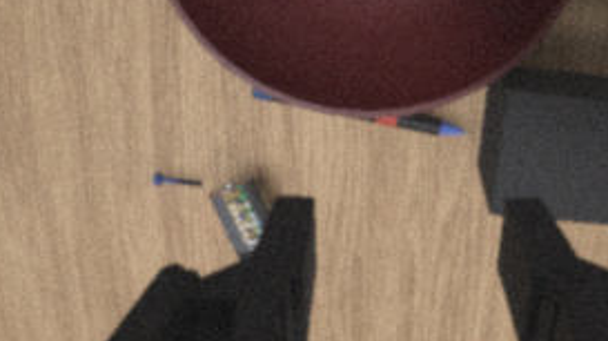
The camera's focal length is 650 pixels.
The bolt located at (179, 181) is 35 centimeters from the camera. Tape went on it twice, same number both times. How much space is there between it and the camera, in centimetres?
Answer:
35 centimeters
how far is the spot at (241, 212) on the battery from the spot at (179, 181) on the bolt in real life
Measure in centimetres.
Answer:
~4.7 centimeters
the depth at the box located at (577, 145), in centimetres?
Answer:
~24.3 centimeters
